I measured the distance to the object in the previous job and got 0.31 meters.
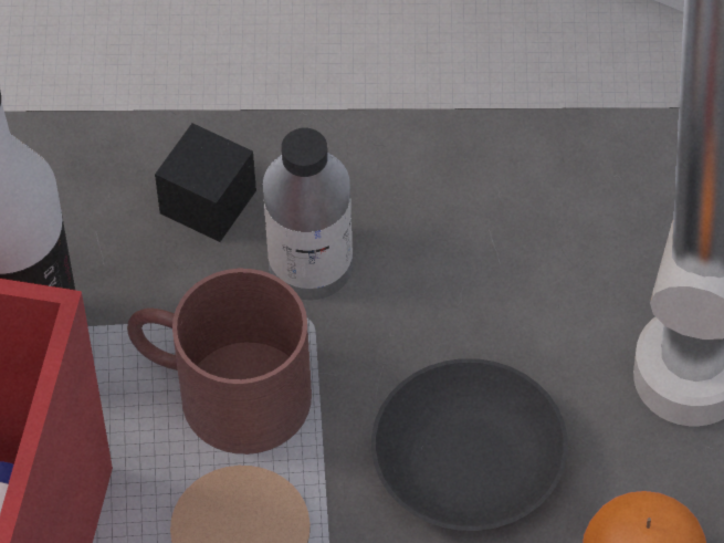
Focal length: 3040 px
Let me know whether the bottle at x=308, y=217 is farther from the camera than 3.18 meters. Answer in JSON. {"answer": false}
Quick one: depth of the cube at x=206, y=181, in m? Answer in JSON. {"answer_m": 2.07}
